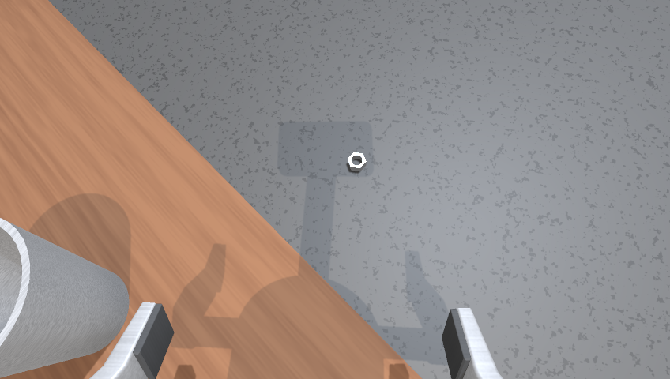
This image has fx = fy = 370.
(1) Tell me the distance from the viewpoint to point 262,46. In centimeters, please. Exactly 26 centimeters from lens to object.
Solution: 26 centimeters
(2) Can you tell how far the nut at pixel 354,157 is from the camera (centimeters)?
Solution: 21.9 centimeters
